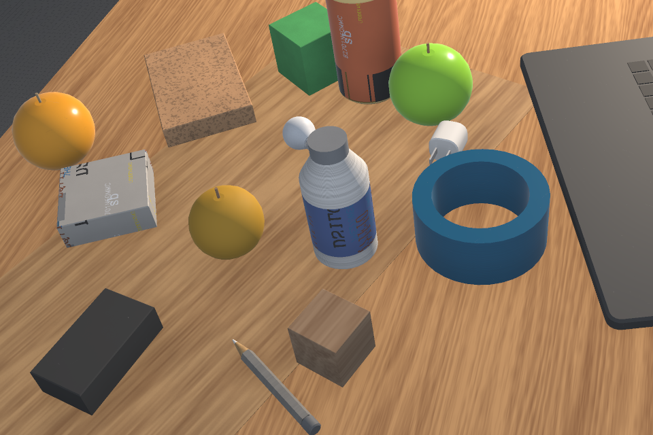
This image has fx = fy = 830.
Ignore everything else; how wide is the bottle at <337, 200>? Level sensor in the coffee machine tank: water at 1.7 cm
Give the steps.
Distance from the camera ~ 64.4 cm
Edge pixels: (304, 204), (370, 190)
Size in pixels = sqrt((370 - 304)**2 + (204 - 190)**2) = 67 px
Actual size = distance from the camera * size in pixels / focal length = 64.4 * 67 / 830 = 5.2 cm
